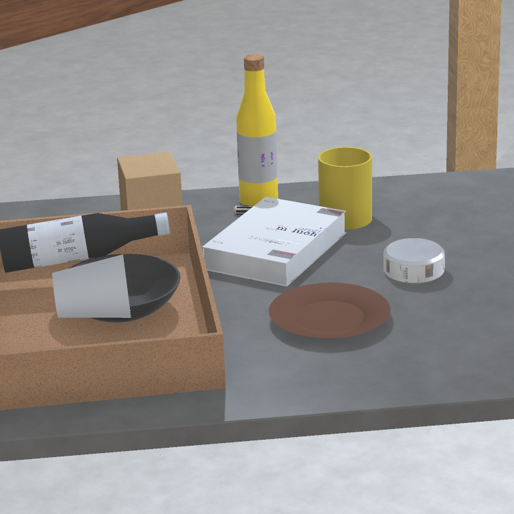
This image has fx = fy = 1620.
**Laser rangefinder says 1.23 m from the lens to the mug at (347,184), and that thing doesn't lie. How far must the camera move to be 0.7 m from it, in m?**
0.53 m.

